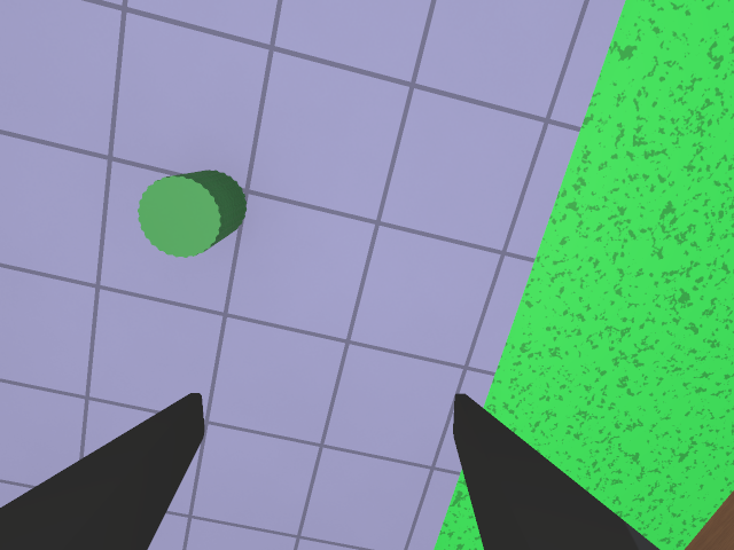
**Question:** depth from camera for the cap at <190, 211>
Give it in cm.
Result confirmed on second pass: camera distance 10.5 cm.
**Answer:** 10.5 cm

